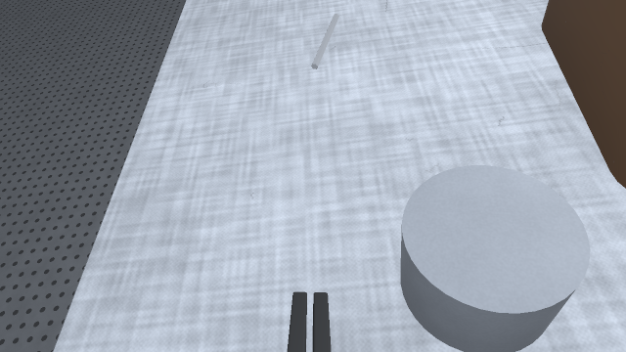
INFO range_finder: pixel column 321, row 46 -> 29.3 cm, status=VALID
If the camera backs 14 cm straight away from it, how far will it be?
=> That would be 43.3 cm.
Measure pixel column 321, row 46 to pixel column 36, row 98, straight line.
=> Pixel column 321, row 46 and pixel column 36, row 98 are 238.5 cm apart.
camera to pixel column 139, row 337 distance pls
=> Along the camera's viewing axis, pixel column 139, row 337 is 17.2 cm out.
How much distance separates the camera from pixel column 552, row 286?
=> Seen from the camera, pixel column 552, row 286 lies at a depth of 12.2 cm.
